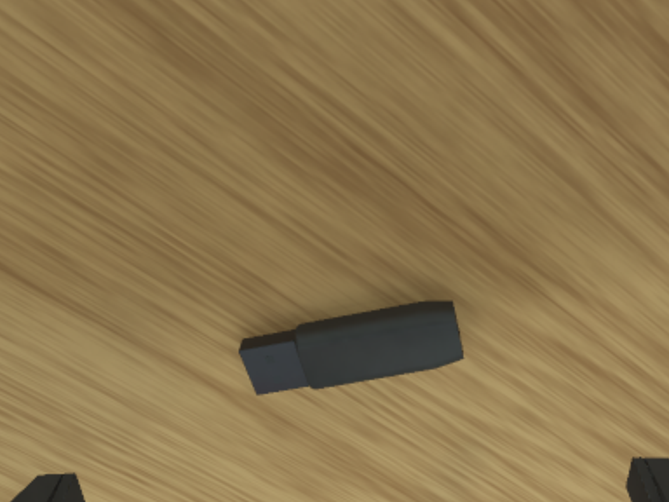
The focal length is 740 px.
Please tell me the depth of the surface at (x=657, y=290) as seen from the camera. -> 5.7 inches
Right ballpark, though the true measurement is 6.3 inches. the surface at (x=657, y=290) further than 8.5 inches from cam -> no
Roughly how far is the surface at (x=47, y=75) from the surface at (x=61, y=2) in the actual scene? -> 0.6 inches
